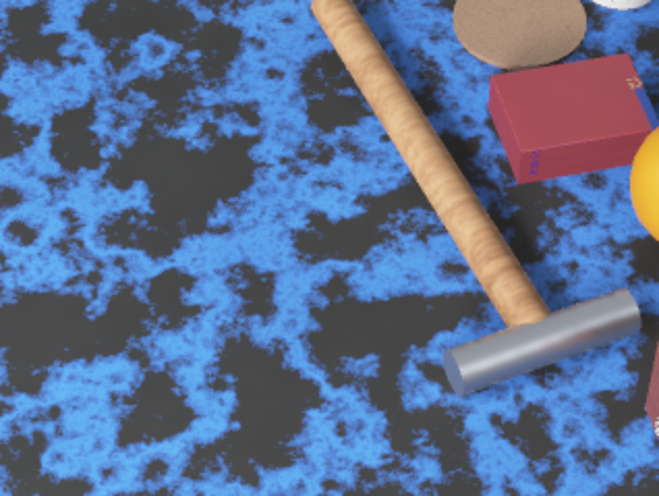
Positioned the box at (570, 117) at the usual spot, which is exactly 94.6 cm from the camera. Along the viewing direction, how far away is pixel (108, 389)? 87.5 cm
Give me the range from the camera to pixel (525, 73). 96.3 cm
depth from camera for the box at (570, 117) 94.6 cm
